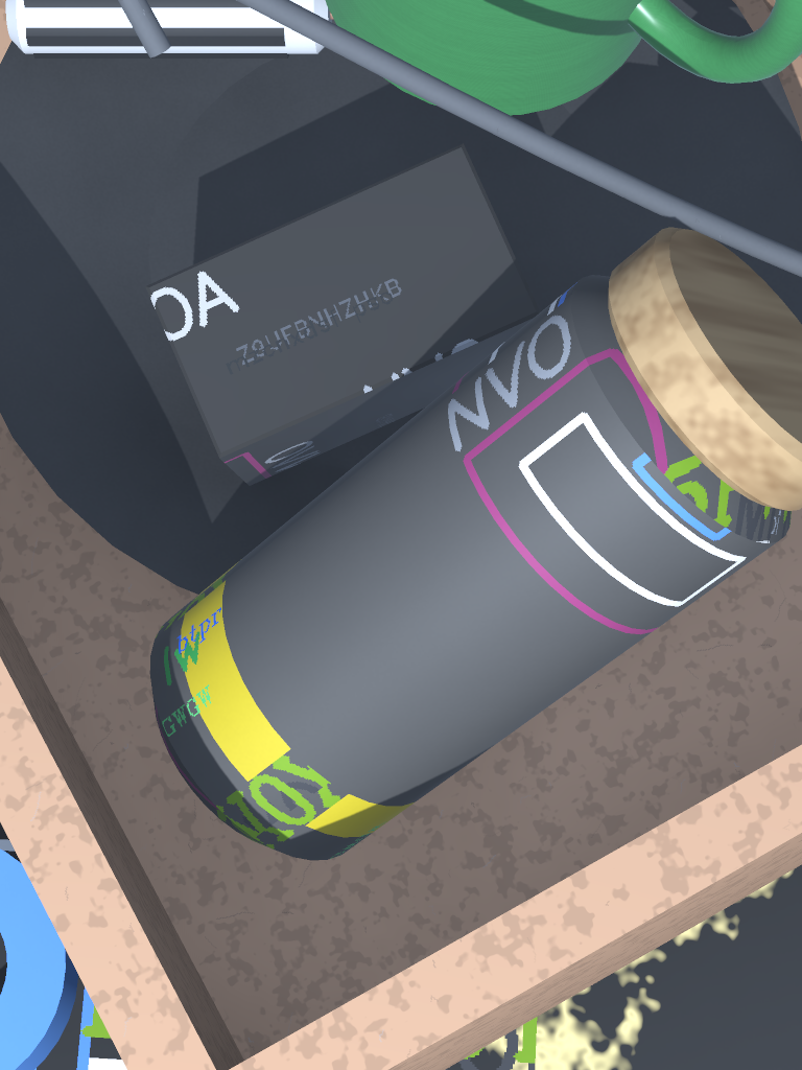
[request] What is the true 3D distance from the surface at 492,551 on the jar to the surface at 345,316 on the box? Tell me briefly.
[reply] Estimated: 8.6 cm.
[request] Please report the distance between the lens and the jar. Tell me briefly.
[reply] I'd say 42.5 cm.
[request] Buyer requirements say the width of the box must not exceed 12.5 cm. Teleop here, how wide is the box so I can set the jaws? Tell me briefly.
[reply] It measures about 7.4 cm.
